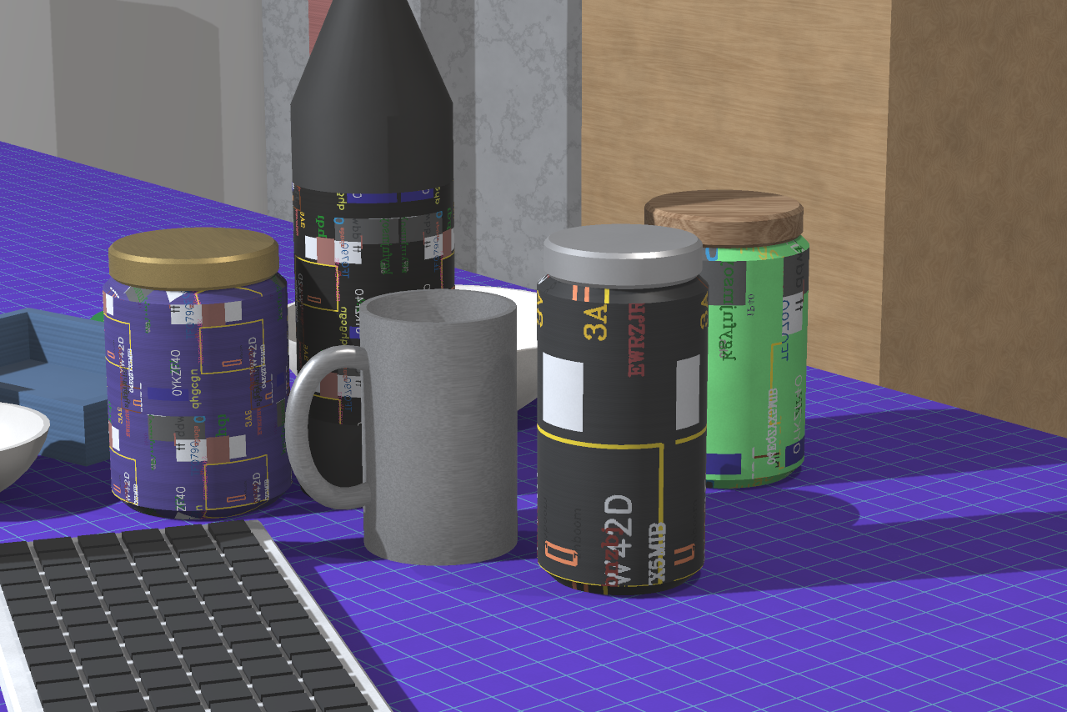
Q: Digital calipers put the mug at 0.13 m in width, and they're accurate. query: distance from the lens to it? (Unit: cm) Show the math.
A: True size ≈ 13.0 cm (from the question)
Opposite edges: (285, 428), (516, 427)
Apparent size = √((516 - 285)² + (428 - 427)²) = 231 px
Focal length ≈ 2490 px
Depth = focal length · true size / apparent size = 2490 · 13.0 / 231 = 140.1 cm
